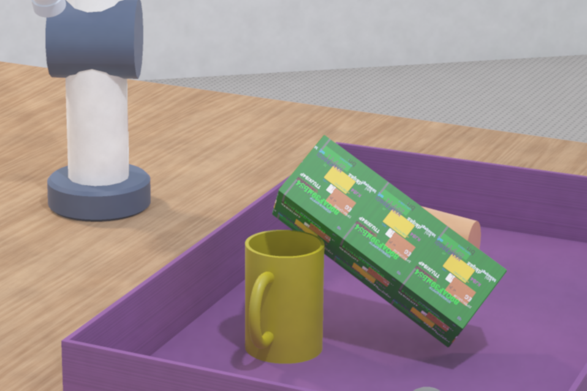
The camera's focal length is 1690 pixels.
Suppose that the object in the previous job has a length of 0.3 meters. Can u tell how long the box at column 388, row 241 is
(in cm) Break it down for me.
Distance ~ 148.7 cm
Endpoints: (294, 171), (478, 309)
Span in the image = sqrt((478 - 294)**2 + (309 - 171)**2) = 230 px
Physical span = distance * span in the image / focal length = 148.7 * 230 / 1690 = 20.2 cm
